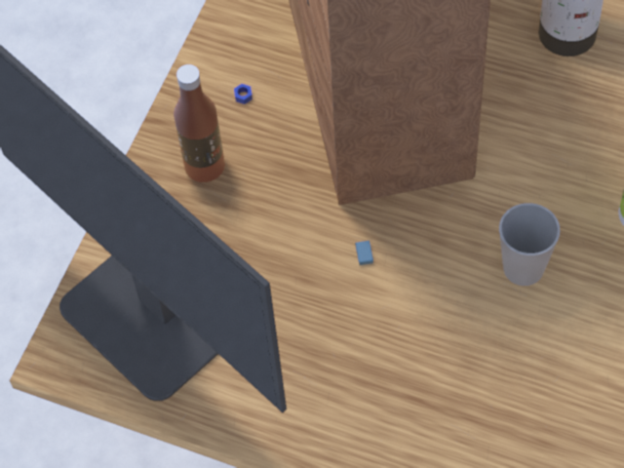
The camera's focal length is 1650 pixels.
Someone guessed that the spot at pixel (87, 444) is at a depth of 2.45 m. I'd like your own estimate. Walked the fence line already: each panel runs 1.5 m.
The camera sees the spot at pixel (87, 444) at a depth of 3.18 m.
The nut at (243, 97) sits 2.45 m from the camera.
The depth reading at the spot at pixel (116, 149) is 1.88 m.
